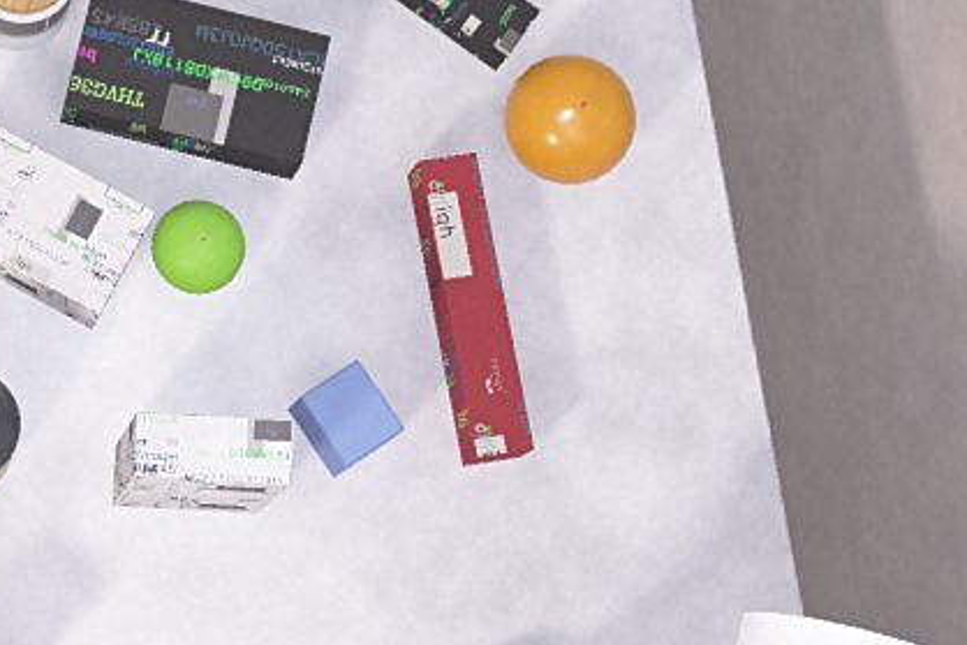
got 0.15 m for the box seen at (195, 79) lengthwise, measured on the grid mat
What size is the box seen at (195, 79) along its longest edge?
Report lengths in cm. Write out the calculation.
Physical size = 15.0 cm (your figure)
No estimate is needed, so the answer is 15.0 cm.
